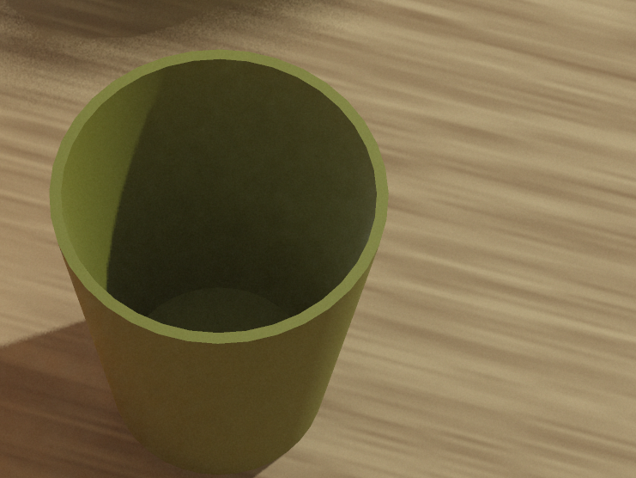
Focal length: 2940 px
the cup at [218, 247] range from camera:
83 cm
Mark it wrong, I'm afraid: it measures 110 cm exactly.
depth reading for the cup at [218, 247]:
110 cm
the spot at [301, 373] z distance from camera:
101 cm
